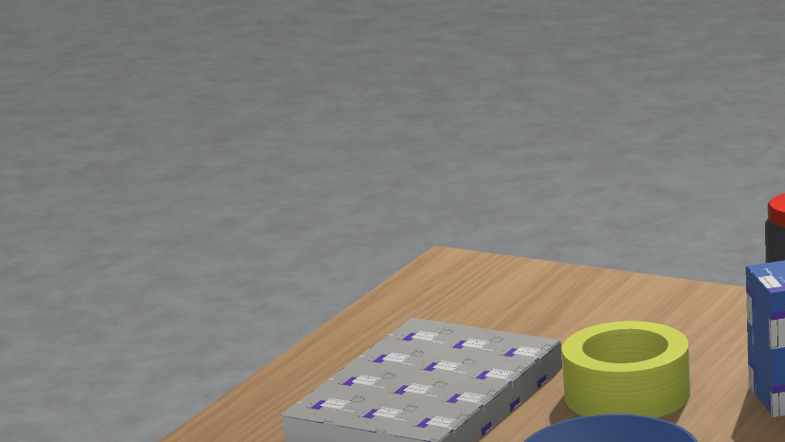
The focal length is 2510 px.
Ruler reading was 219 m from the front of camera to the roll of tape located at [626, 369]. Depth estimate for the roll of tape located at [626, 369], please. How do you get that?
219 m can't be right, so I'll go by the picture.
Actual size ≈ 10.9 cm
Opposite edges: (563, 369), (688, 369)
Apparent size = 688 - 563 = 125 px
Depth = focal length · actual size / apparent size = 2510 · 10.9 / 125 = 218.9 cm
